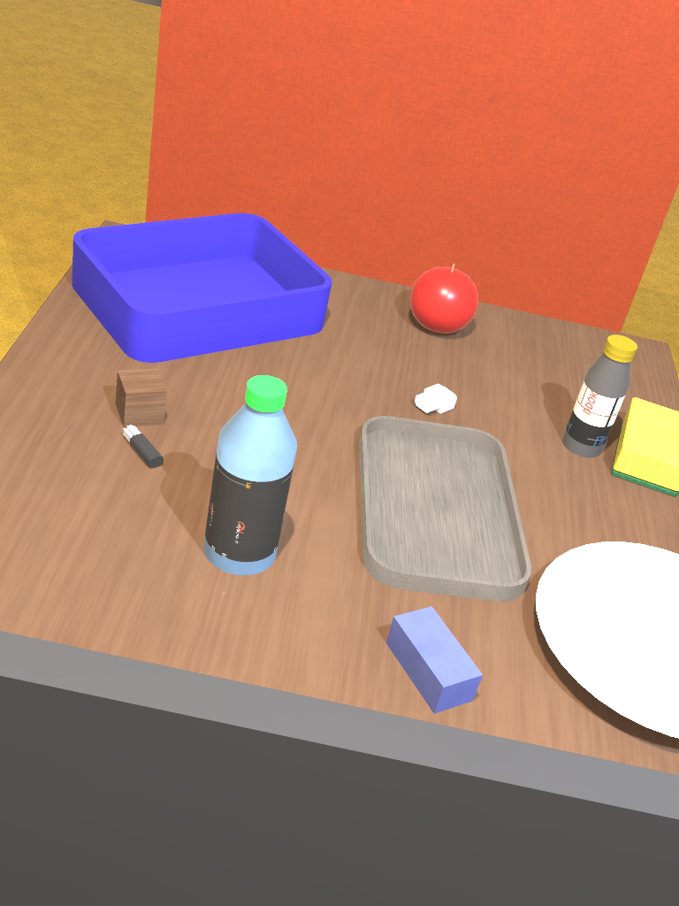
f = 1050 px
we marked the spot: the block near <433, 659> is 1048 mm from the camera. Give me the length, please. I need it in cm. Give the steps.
Distance from the camera = 104.8 cm (from the question)
Edge pixels: (403, 614), (464, 702)
Size in pixels = √((464 - 403)² + (702 - 614)²) = 107 px
Real size = distance from the camera × size in pixels / focal length = 104.8 × 107 / 1050 = 10.7 cm
